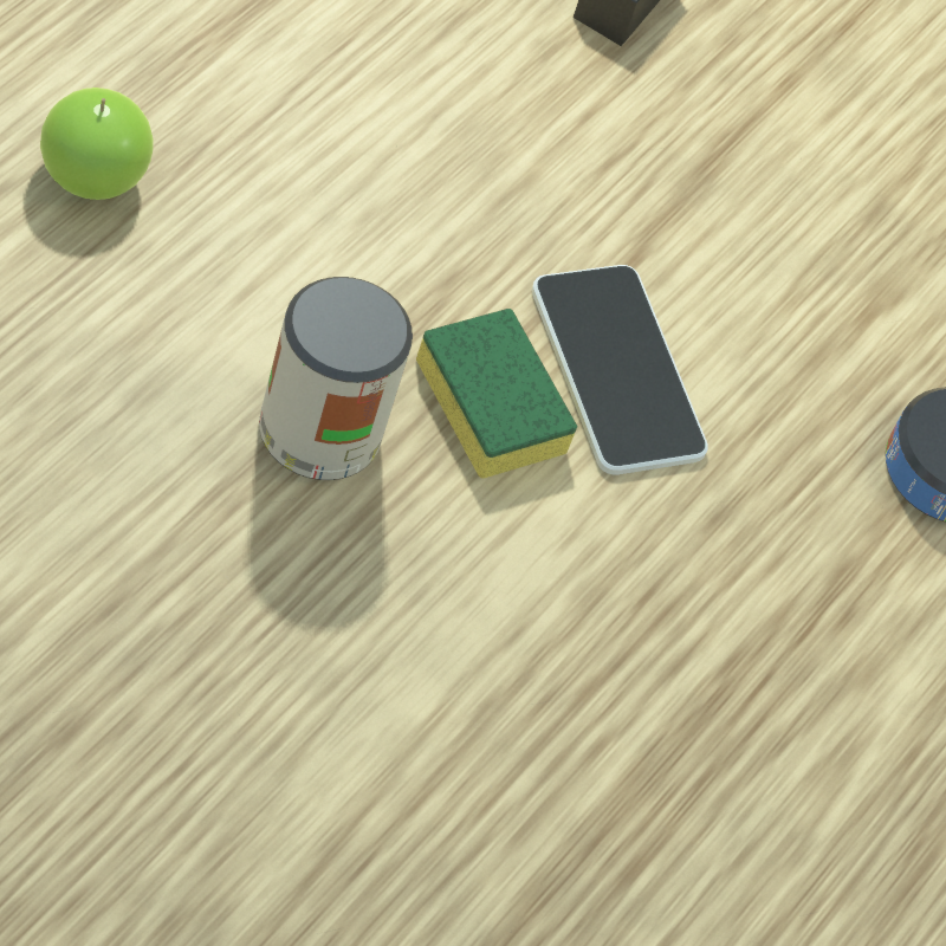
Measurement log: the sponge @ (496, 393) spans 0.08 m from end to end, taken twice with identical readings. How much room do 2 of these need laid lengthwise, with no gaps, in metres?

0.16

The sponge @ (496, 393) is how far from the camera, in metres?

1.45

